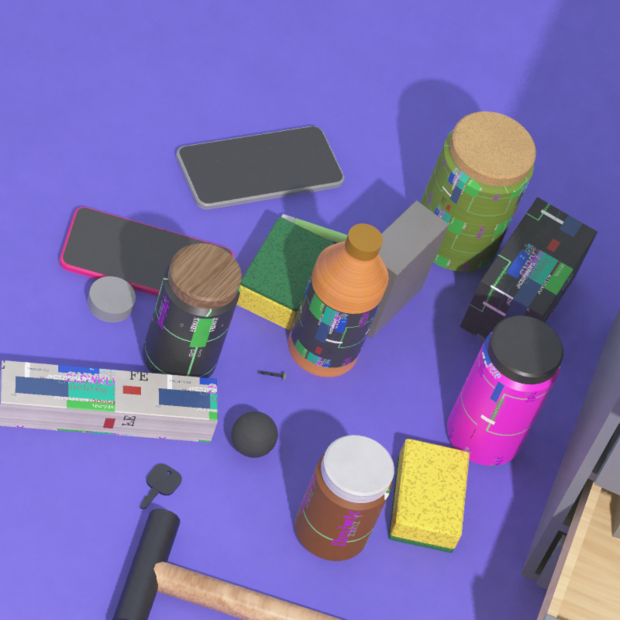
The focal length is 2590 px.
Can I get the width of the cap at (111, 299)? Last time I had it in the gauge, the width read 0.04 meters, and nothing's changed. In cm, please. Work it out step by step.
Physical size ≈ 4.0 cm, as given
So the width is 4.0 cm.
